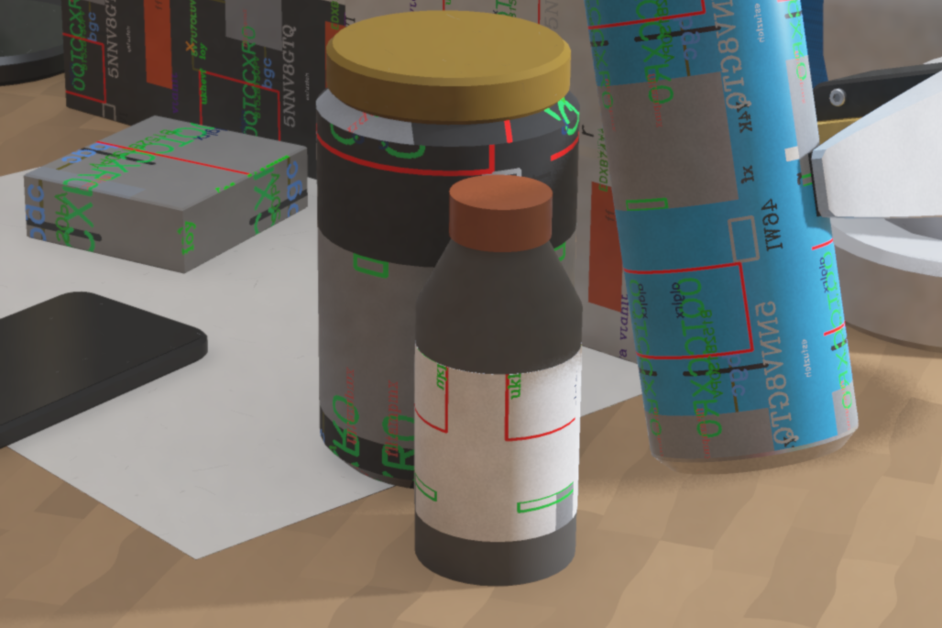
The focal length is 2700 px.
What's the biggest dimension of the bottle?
12.3 cm.
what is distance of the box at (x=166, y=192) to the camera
103.9 cm.
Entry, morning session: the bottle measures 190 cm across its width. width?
190 cm can't be right. It looks like about 4.9 cm.
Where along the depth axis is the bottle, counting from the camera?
78.5 cm.
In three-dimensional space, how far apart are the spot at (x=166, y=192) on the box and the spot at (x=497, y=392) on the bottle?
29.5 cm.
